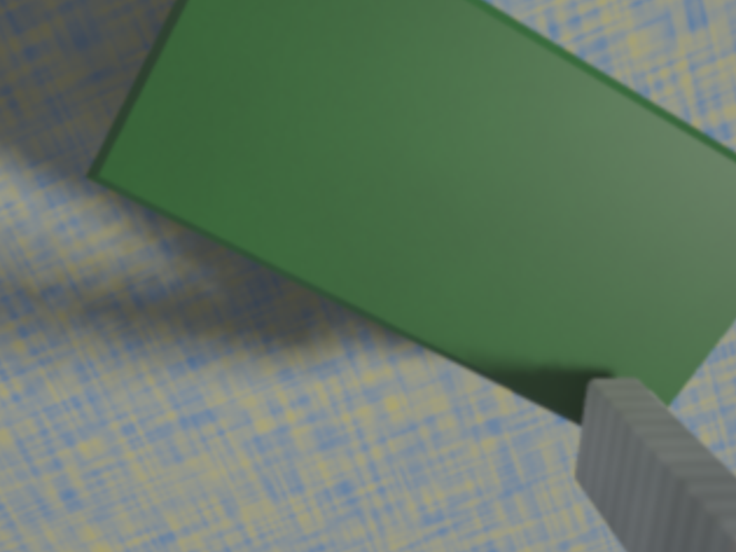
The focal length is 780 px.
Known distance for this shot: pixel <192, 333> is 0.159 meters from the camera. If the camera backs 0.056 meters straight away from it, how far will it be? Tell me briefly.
That would be 0.215 meters.
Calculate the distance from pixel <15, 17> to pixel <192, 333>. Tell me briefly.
0.071 meters
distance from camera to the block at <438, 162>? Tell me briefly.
It's 0.119 meters away.
